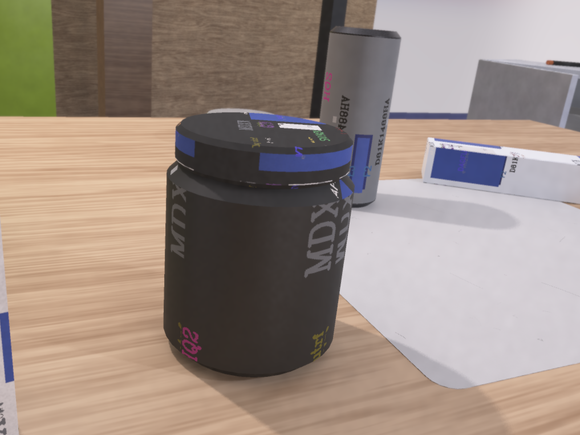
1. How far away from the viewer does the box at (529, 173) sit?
20 in
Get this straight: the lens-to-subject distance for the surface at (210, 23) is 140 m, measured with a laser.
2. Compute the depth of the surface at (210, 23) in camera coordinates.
About 144.8 in, going by the photo. Is 140 m a typo?
